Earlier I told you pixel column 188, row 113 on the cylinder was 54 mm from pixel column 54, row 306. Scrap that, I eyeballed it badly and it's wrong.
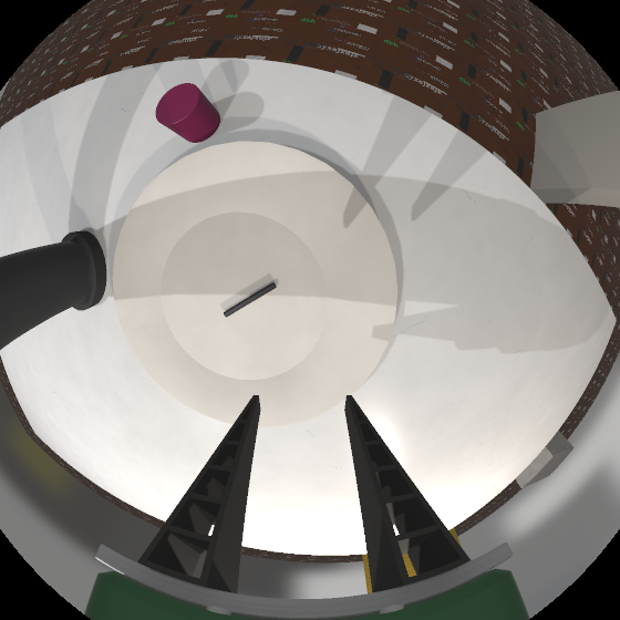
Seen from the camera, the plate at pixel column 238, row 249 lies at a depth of 179 mm.
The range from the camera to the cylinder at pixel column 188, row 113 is 105 mm.
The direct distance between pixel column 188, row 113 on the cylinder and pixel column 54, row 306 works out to 198 mm.
